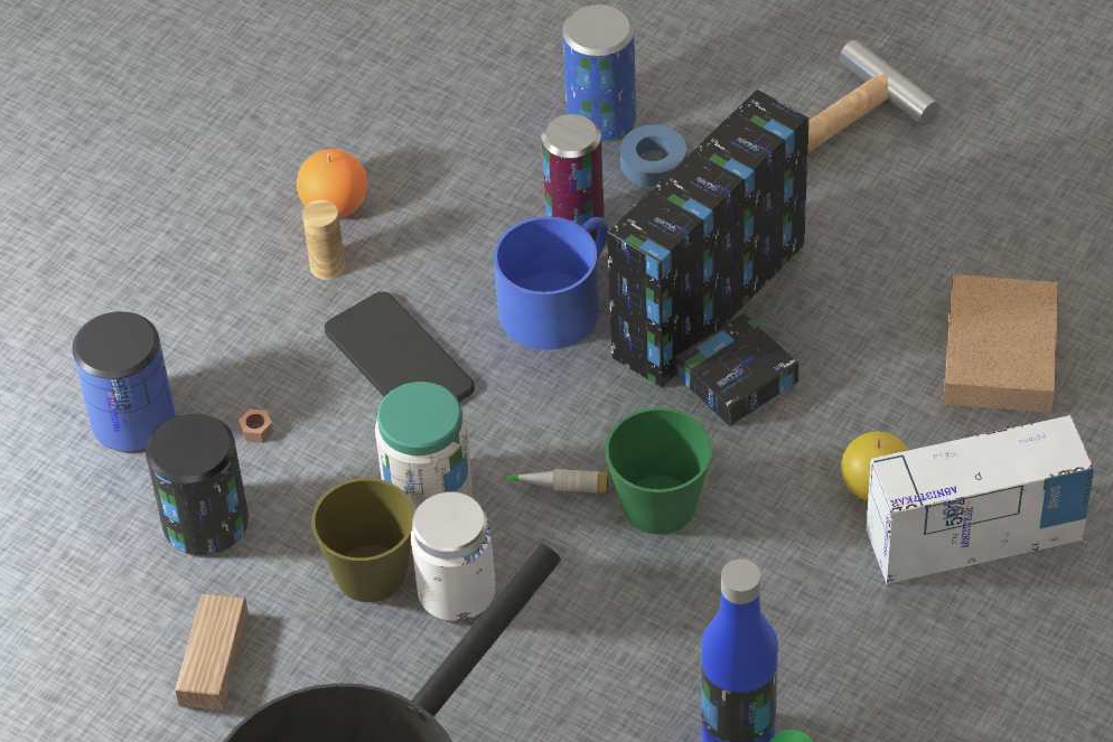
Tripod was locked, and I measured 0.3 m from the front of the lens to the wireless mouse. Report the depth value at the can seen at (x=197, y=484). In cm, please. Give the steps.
Physical size ≈ 7.3 cm
Edges: (154, 492), (241, 475)
Size in pixels = √((241 - 154)² + (492 - 475)²) = 89 px
Focal length ≈ 3190 px
Depth = focal length · physical size / size in pixels = 3190 · 7.3 / 89 = 261.7 cm
